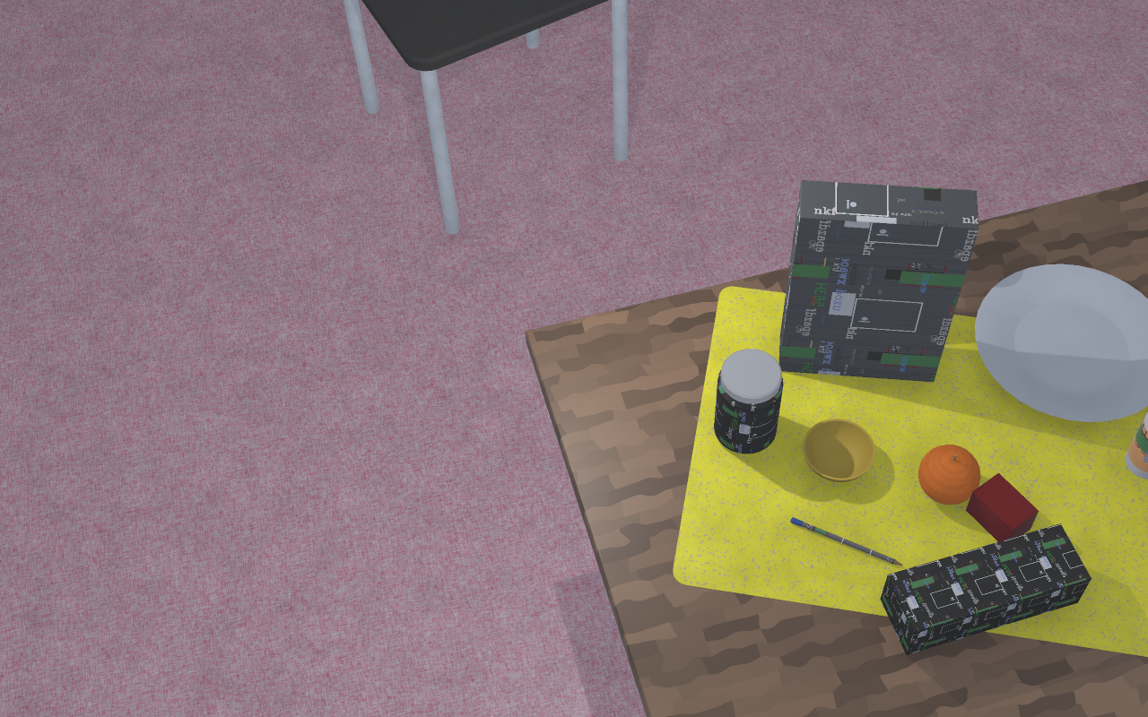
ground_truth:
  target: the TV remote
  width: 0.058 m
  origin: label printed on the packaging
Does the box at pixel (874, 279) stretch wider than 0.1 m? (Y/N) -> Y
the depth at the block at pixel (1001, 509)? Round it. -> 1.7 m
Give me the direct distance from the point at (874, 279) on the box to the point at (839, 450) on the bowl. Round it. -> 0.2 m
